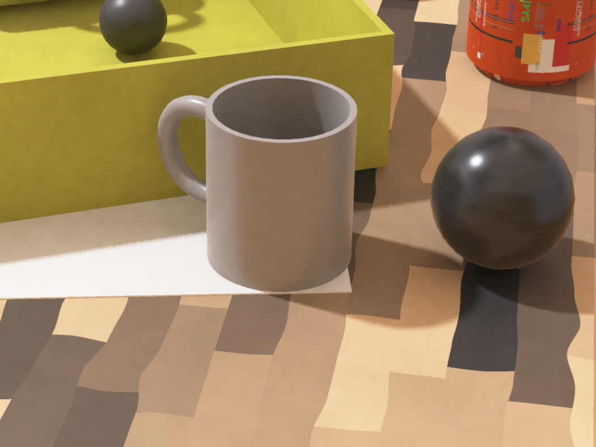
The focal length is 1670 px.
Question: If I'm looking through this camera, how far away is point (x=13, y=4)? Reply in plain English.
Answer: The camera sees point (x=13, y=4) at a depth of 1034 mm.

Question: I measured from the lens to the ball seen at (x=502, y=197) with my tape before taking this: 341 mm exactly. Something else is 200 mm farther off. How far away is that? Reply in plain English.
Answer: Going by the figure you gave, it's 541 mm.

